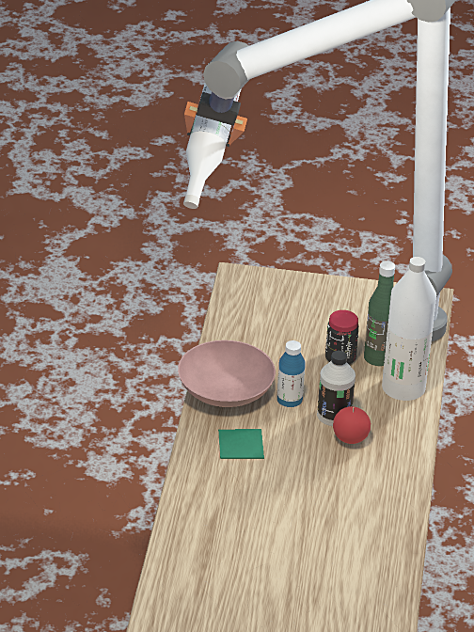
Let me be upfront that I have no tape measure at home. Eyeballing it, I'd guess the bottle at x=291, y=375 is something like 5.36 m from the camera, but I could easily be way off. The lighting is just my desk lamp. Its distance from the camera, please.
4.32 m
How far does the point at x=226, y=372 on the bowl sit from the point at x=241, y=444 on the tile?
0.22 m
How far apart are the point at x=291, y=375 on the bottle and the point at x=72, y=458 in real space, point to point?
0.97 m
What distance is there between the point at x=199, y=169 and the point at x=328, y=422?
0.6 m
